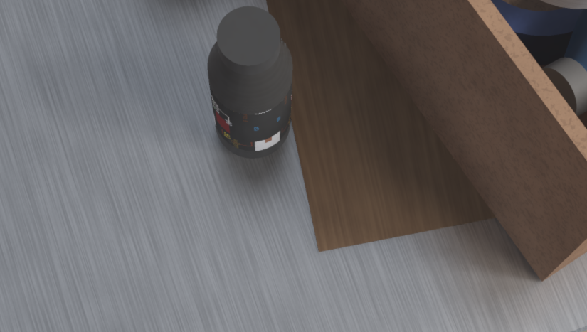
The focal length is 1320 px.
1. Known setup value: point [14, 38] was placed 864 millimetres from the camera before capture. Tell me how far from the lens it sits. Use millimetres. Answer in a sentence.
The camera is 864 millimetres from point [14, 38].
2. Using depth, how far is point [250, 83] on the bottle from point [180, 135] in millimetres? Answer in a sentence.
I get 135 millimetres.
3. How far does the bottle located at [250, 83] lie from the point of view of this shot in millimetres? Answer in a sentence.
The depth is 725 millimetres.
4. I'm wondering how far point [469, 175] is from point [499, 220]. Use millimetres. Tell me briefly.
34 millimetres
